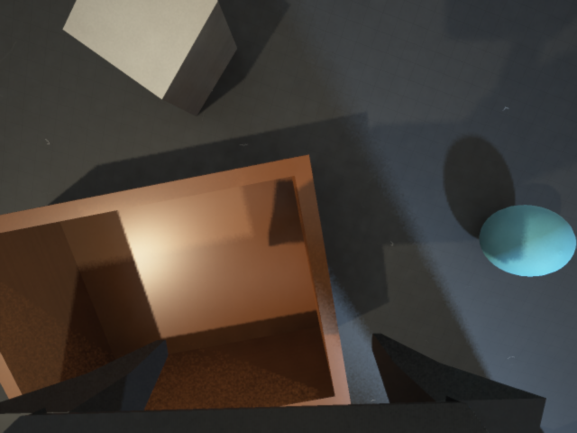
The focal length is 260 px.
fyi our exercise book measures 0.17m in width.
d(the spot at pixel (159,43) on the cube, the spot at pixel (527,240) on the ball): 0.191m
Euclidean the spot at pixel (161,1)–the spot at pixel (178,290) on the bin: 0.147m
